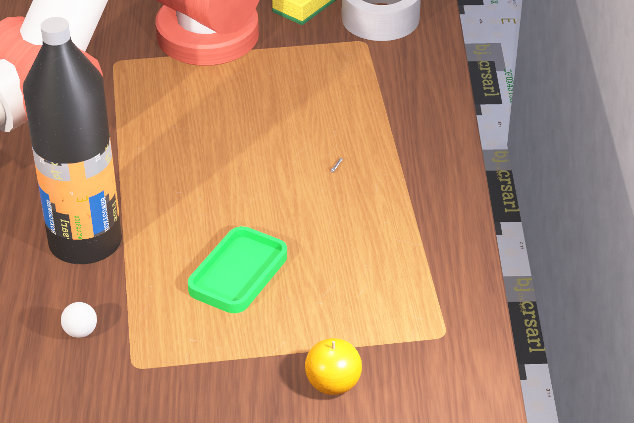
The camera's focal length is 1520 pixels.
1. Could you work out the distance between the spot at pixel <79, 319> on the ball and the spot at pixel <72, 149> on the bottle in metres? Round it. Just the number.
0.2
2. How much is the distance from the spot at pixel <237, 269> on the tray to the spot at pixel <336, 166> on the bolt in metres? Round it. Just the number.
0.2
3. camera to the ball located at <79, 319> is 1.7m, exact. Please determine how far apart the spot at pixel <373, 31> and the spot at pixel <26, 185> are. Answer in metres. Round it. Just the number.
0.5
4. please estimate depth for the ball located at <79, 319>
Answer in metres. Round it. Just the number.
1.7
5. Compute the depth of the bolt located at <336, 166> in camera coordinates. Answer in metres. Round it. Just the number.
1.9
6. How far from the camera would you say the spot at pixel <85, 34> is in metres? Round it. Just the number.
1.9
